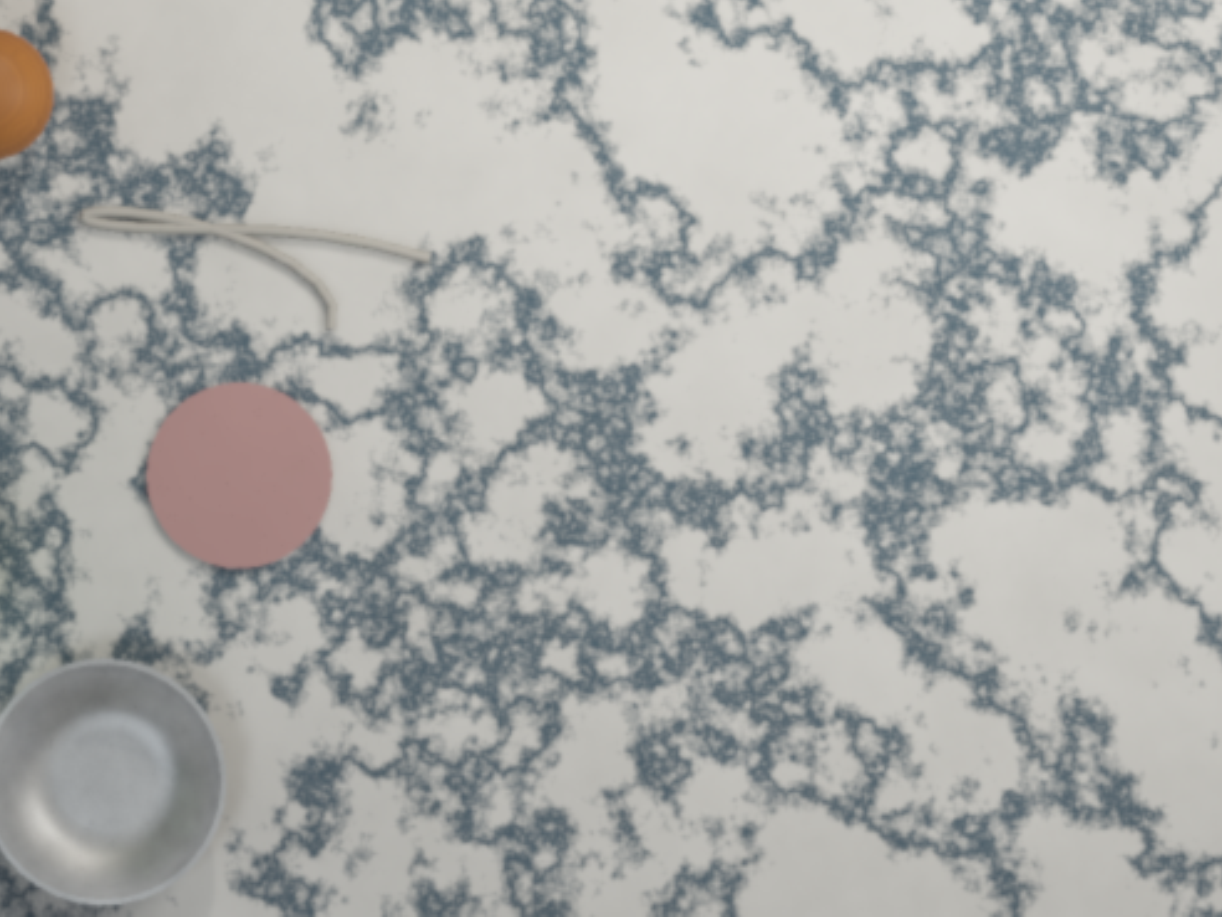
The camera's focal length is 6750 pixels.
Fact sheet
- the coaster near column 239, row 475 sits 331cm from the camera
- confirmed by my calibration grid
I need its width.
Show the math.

Depth = 331.0 cm (from the question)
Opposite edges: (175, 540), (305, 410)
Span in pixels = sqrt((305 - 175)^2 + (540 - 410)^2) = 184 px
True span = depth * span in pixels / focal length = 331.0 * 184 / 6750 = 9.0 cm
